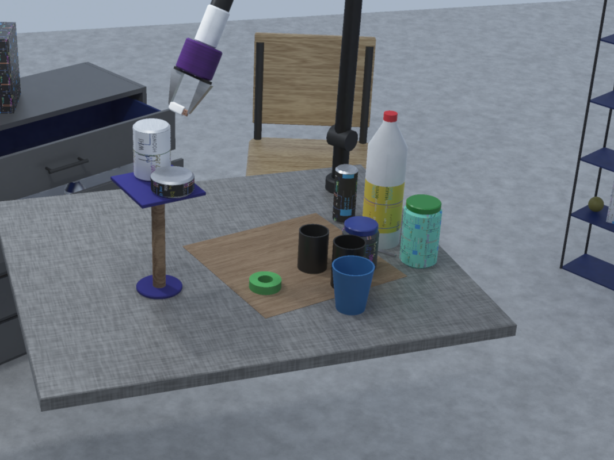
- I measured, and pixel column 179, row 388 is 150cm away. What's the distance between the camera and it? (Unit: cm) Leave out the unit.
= 150
